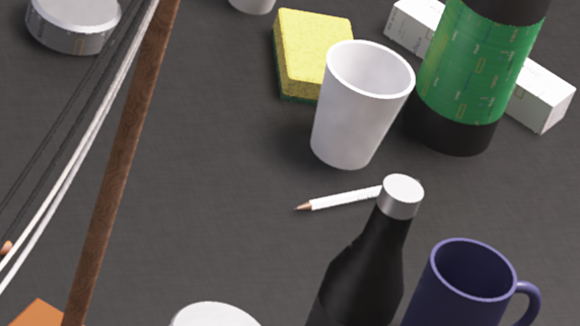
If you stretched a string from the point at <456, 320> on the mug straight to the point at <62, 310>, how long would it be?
Approximately 0.31 m
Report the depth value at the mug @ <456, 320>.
Approximately 1.62 m
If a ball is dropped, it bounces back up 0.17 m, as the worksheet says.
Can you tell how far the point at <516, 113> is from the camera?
Approximately 1.97 m
